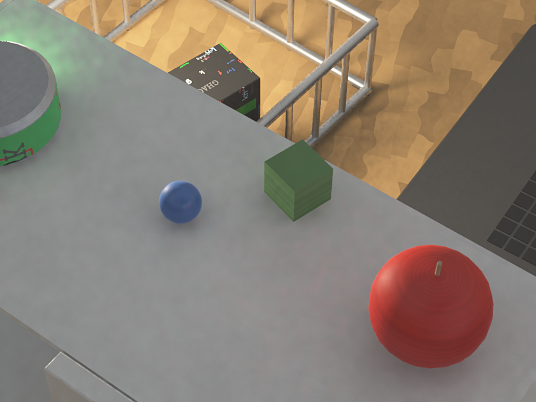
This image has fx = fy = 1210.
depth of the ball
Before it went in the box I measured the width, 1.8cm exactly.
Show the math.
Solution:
Physical size ≈ 1.8 cm, as given
Edge pixels: (165, 217), (195, 187)
Apparent size = √((195 − 165)² + (217 − 187)²) = 42 px
Depth = focal length × physical size ÷ apparent size = 1210 × 1.8 ÷ 42 = 51.9 cm
